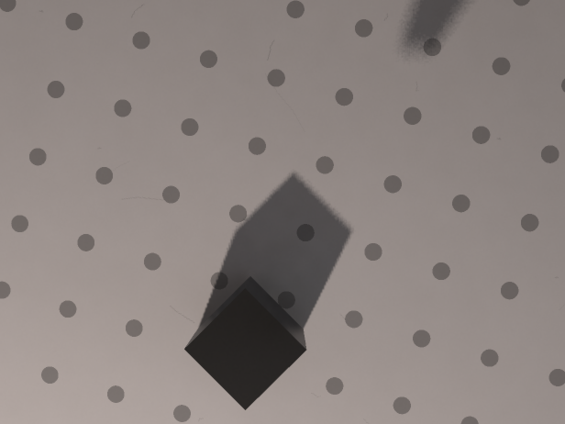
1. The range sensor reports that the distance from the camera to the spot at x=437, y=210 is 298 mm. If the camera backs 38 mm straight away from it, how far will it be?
336 mm
